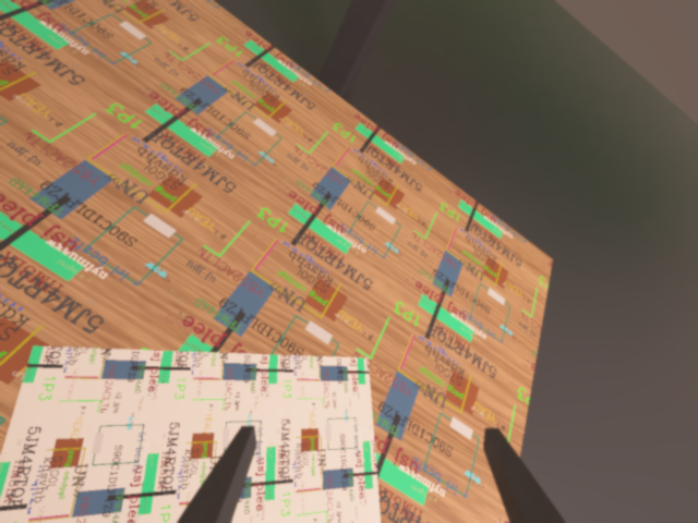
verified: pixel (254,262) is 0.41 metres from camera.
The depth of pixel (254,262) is 0.41 metres.
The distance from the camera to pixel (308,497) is 0.34 metres.
